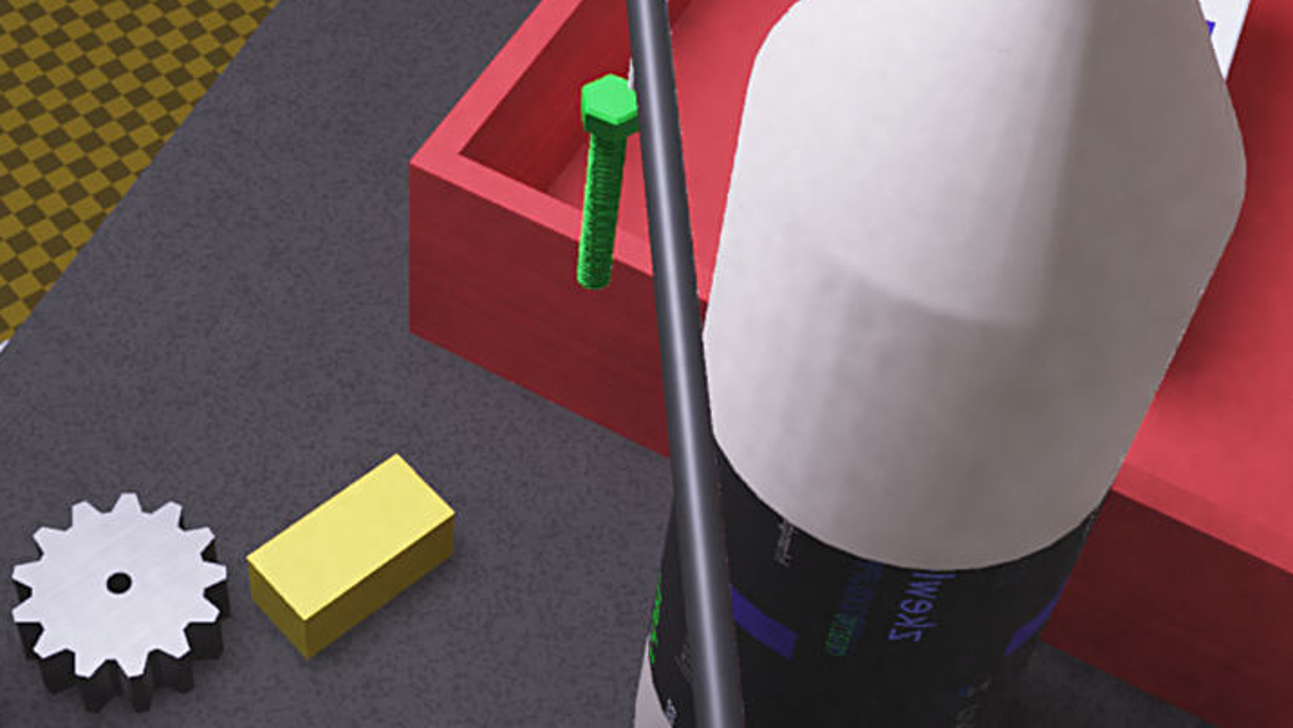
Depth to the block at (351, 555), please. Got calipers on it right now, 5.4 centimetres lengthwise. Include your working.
True span = 5.4 cm (as stated)
Edge pixels: (268, 615), (434, 494)
Span in the image = √((434 − 268)² + (615 − 494)²) = 205 px
Focal length ≈ 2150 px
Distance = focal length × true span / span in the image = 2150 × 5.4 / 205 = 56.6 cm
